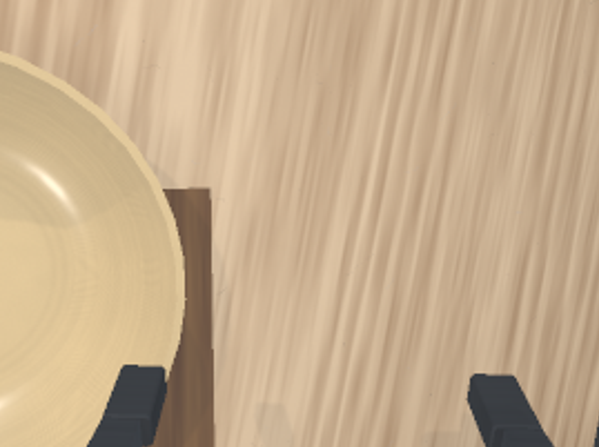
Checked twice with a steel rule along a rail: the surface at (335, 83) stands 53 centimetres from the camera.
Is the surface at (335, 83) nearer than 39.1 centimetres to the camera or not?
nope
